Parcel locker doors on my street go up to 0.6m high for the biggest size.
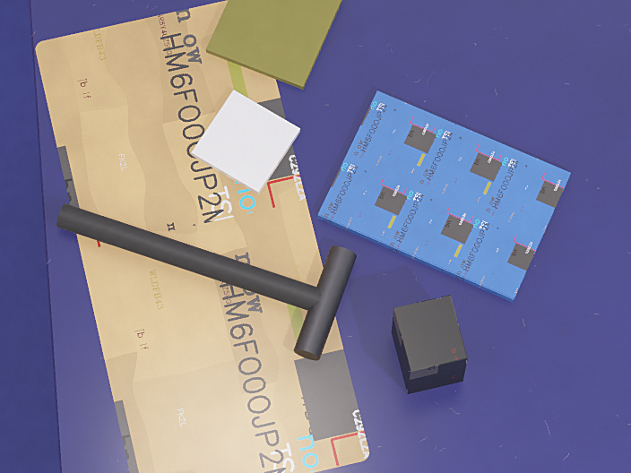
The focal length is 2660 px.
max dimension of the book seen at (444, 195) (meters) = 0.2
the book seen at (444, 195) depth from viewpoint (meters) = 2.6
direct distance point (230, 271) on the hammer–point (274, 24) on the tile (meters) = 0.3
